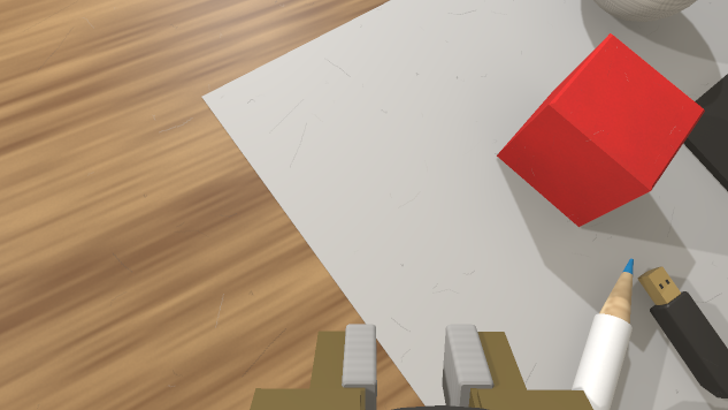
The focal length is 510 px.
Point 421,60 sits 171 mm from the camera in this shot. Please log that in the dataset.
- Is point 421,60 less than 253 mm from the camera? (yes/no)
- yes
